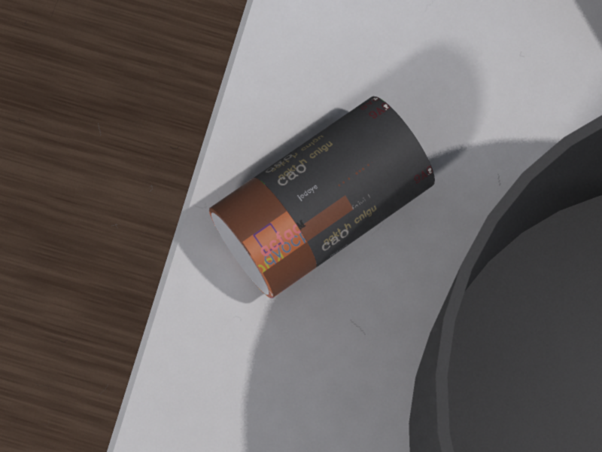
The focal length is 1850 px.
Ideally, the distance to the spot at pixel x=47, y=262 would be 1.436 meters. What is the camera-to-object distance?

Approximately 1.419 meters

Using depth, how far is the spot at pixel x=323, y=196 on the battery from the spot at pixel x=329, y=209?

Approximately 0.004 meters

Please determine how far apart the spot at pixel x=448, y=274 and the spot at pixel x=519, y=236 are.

Approximately 0.025 meters

